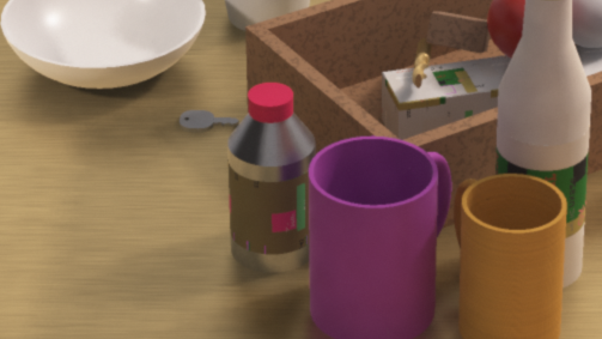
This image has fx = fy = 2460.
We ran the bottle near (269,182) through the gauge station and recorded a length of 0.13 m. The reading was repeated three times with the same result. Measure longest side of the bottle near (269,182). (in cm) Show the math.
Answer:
True size = 13.0 cm (your figure)
No estimate is needed, so the answer is 13.0 cm.
